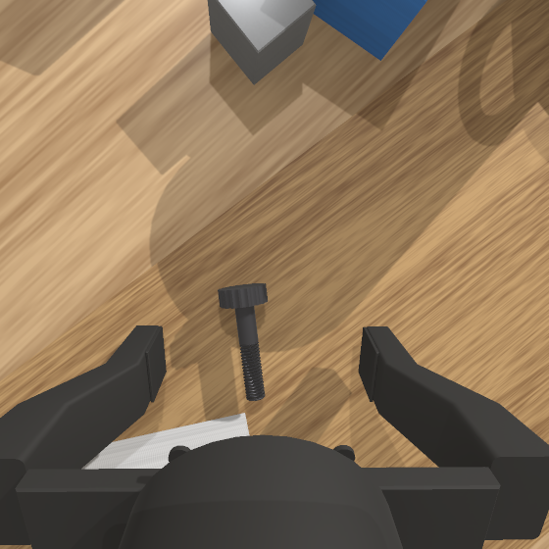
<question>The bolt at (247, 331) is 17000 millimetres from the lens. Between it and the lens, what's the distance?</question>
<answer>Roughly 151 millimetres. The 17000 millimetres figure must have the wrong number or unit.</answer>
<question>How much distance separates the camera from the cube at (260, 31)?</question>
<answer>134 millimetres</answer>
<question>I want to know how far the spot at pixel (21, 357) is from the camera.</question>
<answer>157 millimetres</answer>
